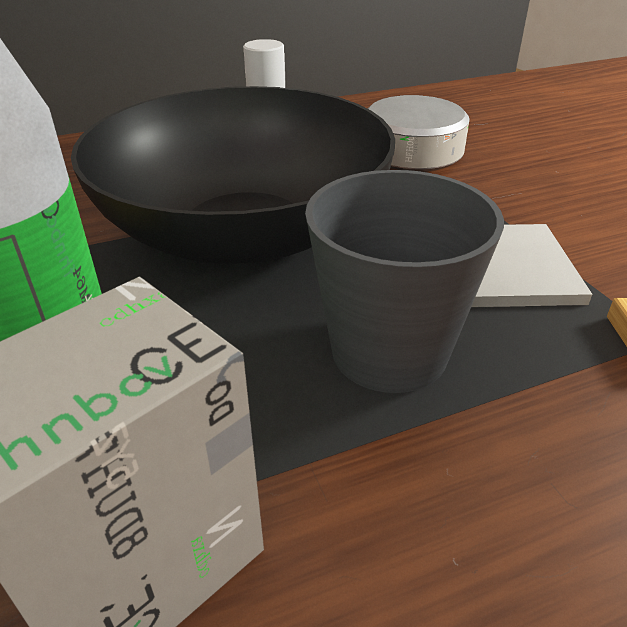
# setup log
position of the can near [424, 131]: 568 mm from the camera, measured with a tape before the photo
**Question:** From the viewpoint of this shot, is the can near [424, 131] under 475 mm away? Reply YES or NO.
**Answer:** NO

